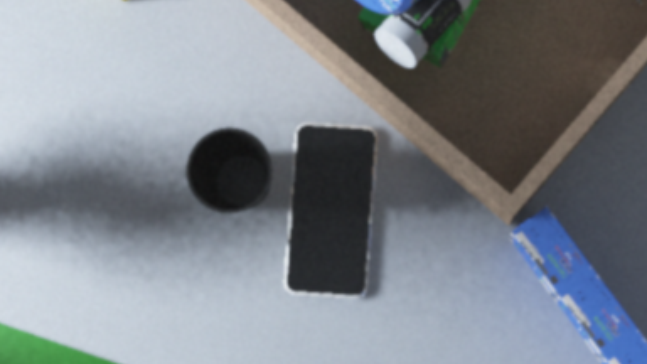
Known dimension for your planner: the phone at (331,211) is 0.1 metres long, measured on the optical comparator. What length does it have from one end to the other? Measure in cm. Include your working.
True size = 10.0 cm (as stated)
No estimate is needed, so the answer is 10.0 cm.
